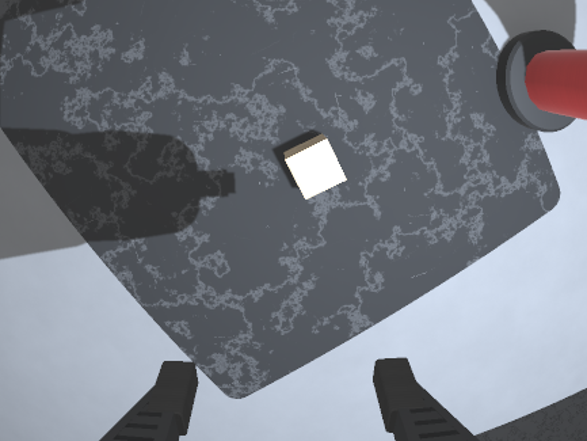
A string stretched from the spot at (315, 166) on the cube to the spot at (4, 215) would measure 297 mm.
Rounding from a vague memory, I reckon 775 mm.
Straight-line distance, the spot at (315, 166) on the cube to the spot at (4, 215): 297 mm.
